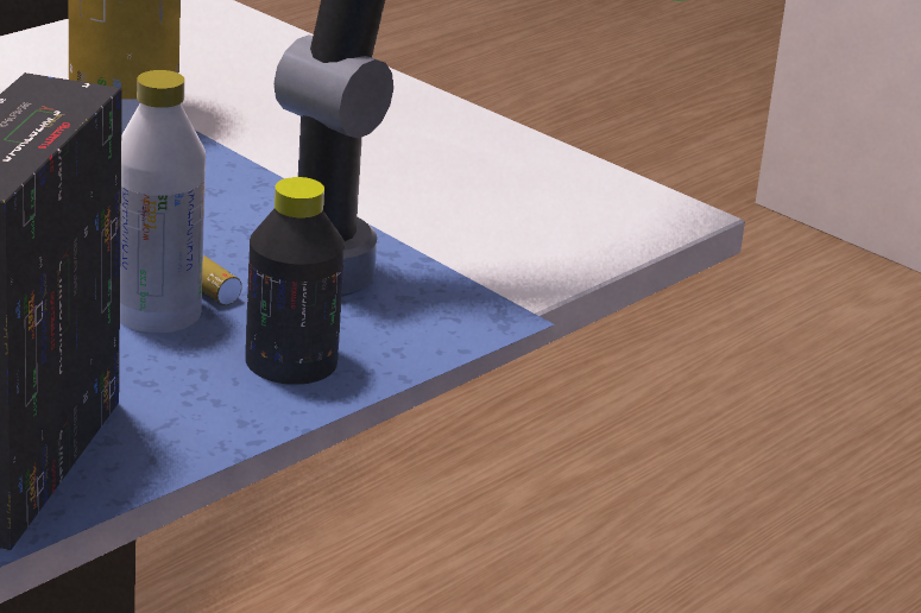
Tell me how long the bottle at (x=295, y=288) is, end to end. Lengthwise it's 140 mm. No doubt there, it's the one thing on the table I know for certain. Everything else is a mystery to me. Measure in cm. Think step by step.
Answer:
Actual size = 14.0 cm, as given
So the length is 14.0 cm.
